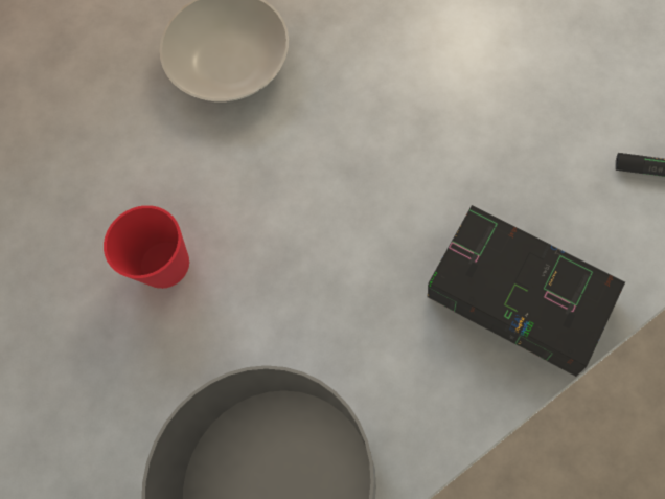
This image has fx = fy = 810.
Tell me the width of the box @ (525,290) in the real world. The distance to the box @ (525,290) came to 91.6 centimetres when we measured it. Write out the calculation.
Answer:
Depth = 91.6 cm (as stated)
Edge pixels: (501, 336), (548, 243)
Size in the image = √((548 - 501)² + (336 - 243)²) = 104 px
Actual size = depth · size in the image / focal length = 91.6 · 104 / 810 = 11.8 cm
